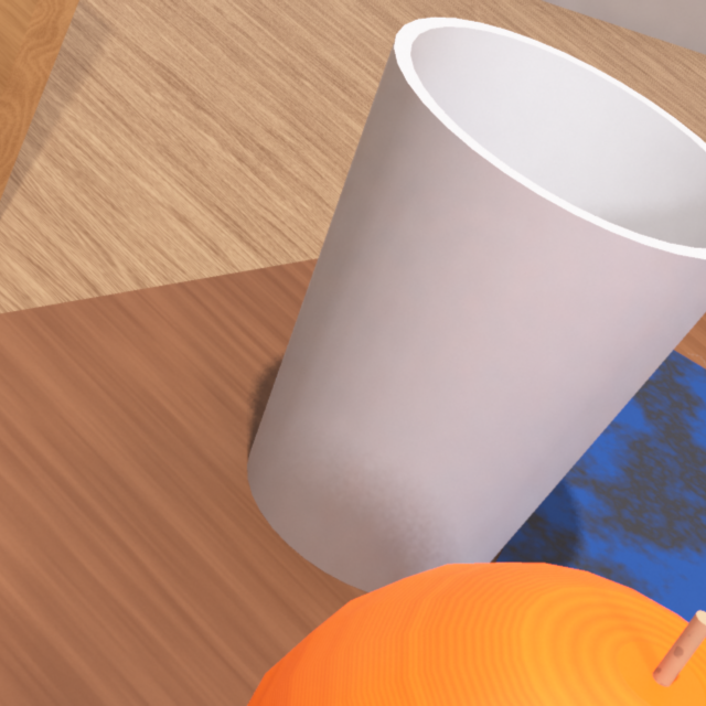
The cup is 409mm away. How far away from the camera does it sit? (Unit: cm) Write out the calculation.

Distance: about 40.9 cm, as given
Answer: 40.9 cm
